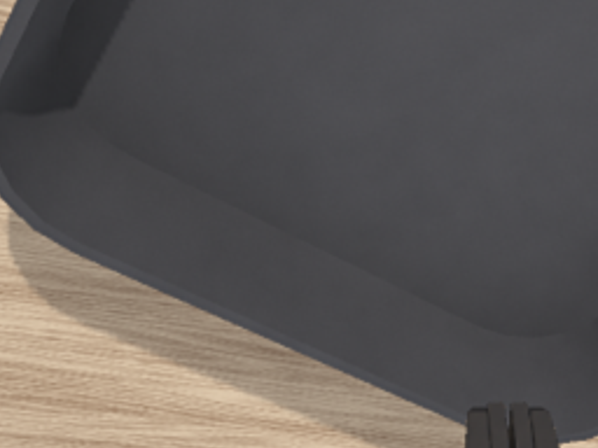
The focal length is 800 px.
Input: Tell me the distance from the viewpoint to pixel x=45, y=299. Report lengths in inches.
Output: 12.5 inches
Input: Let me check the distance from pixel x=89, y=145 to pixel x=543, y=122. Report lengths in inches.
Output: 5.5 inches
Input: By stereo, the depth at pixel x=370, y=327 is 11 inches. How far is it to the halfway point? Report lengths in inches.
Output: 5.5 inches
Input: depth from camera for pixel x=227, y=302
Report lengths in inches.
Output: 10.1 inches
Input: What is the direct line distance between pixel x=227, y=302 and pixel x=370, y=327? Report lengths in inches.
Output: 2 inches
